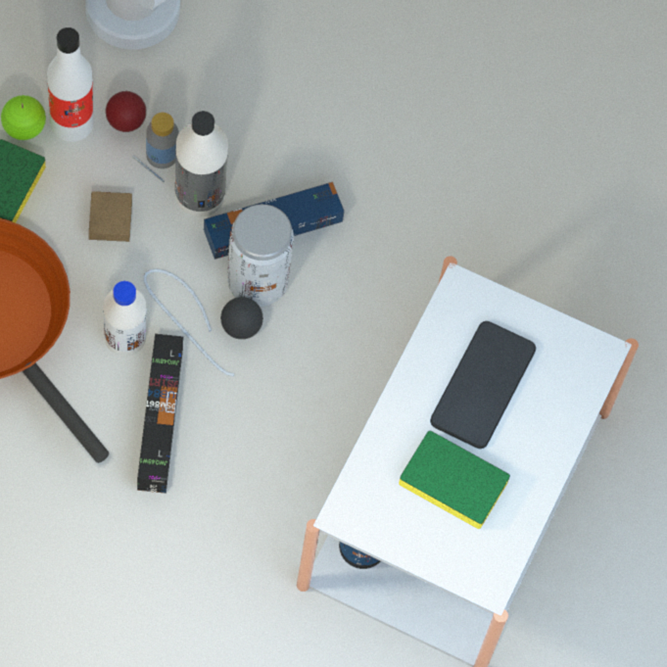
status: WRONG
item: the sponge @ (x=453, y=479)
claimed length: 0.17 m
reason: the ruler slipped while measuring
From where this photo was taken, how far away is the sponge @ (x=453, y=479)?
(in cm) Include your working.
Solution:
Physical size ≈ 11.5 cm
Opposite edges: (412, 456), (496, 503)
Size in pixels = √((496 − 412)² + (503 − 456)²) = 96 px
Focal length ≈ 2690 px
Distance from the camera = focal length × physical size / size in pixels = 2690 × 11.5 / 96 = 322.2 cm
